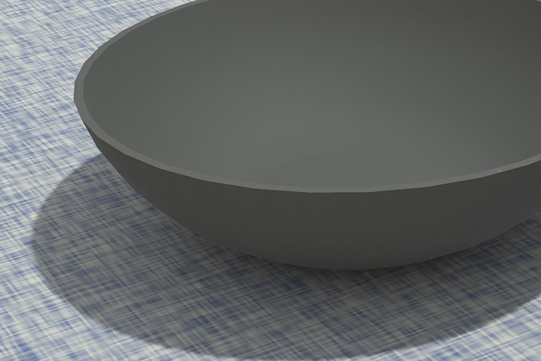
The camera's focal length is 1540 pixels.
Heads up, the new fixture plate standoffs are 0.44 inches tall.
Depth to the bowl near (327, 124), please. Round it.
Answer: 23 inches
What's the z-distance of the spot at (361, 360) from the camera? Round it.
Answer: 17 inches
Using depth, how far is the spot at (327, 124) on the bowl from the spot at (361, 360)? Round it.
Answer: 6 inches
